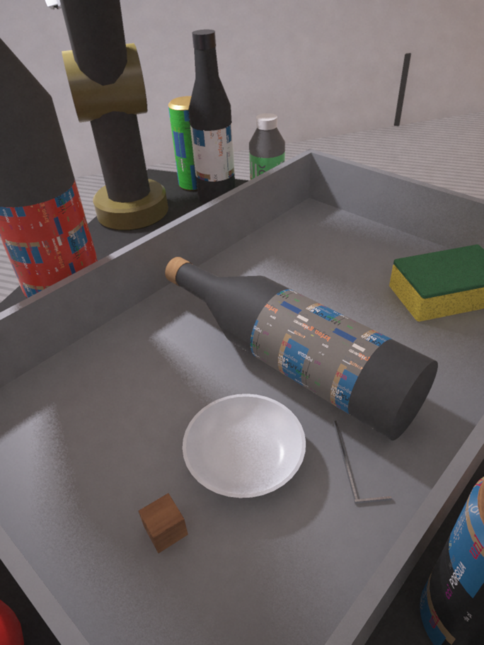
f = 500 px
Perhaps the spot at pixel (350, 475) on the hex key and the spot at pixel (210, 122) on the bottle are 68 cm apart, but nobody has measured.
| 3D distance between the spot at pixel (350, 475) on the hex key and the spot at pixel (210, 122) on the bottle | 50.8 cm. |
